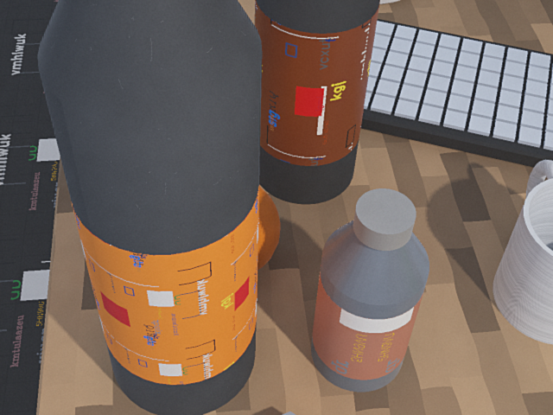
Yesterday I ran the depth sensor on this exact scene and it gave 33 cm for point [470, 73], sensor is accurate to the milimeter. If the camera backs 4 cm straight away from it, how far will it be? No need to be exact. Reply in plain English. It works out to 37 cm.
